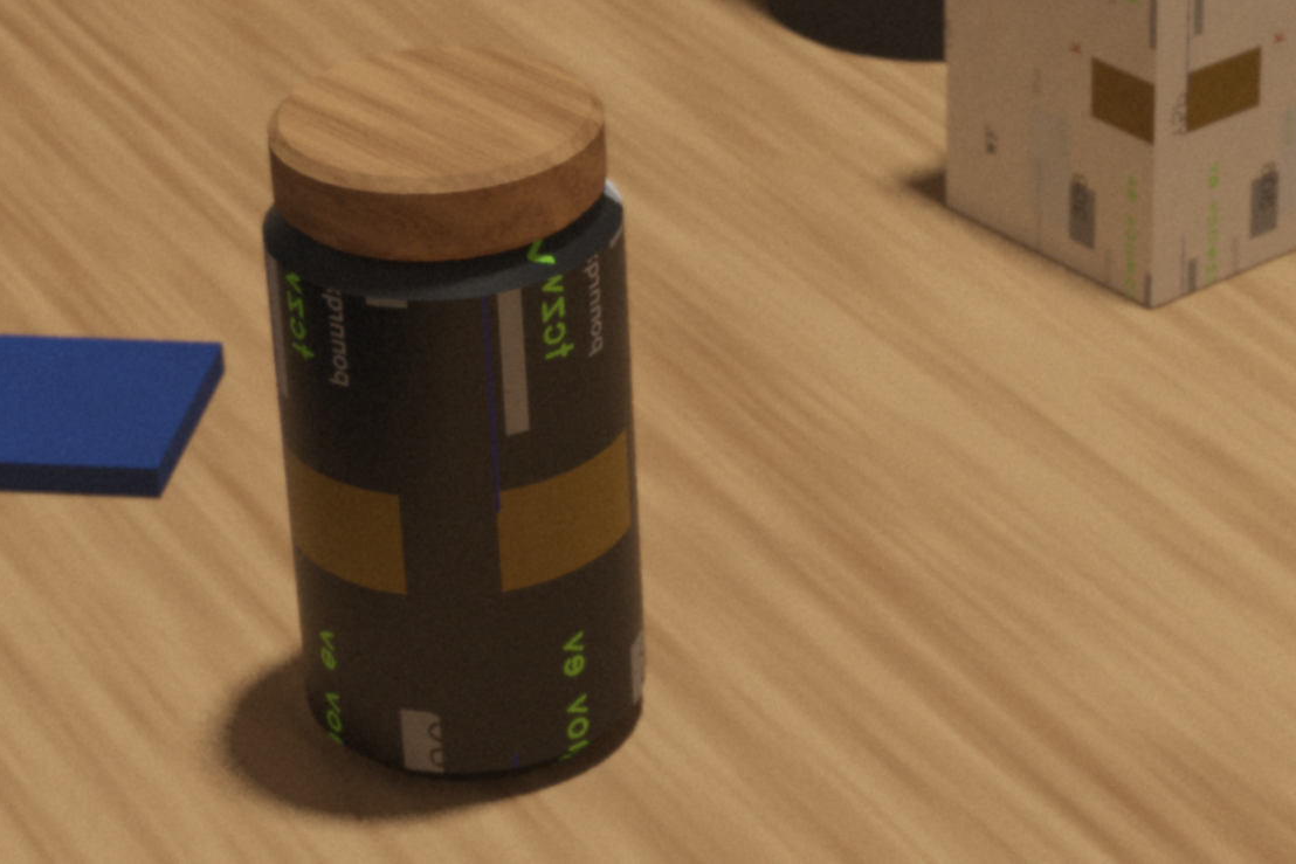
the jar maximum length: 0.13 m
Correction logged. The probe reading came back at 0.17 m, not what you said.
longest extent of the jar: 0.17 m
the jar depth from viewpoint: 0.9 m
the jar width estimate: 0.08 m
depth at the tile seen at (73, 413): 1.1 m
